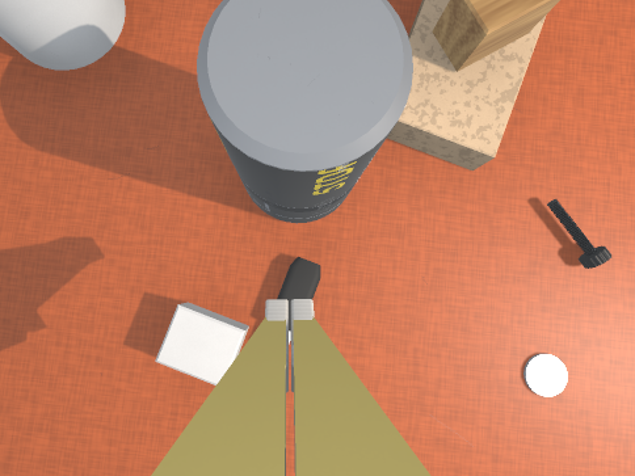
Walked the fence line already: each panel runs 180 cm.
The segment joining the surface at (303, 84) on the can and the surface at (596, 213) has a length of 21.4 cm.
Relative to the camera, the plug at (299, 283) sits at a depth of 22.1 cm.
